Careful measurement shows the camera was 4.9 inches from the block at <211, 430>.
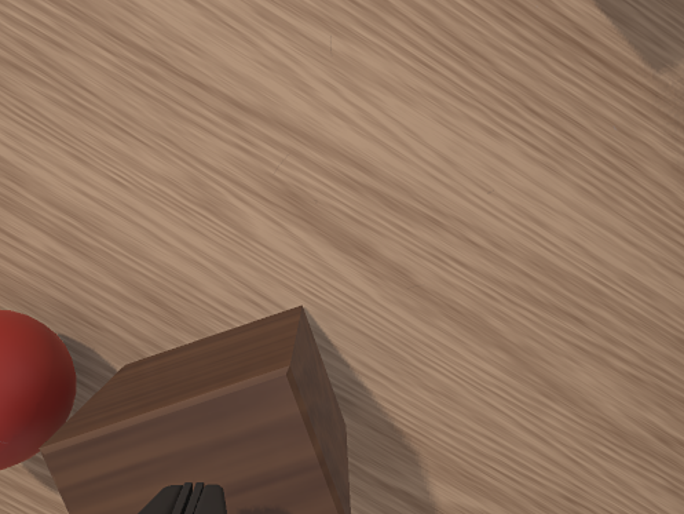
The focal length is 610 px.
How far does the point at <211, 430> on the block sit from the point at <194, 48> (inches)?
It comes to 4.1 inches.
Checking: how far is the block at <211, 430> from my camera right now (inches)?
4.9 inches.
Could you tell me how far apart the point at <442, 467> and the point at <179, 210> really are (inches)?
Straight line: 4.4 inches.
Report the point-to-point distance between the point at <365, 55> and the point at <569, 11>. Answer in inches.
2.2 inches
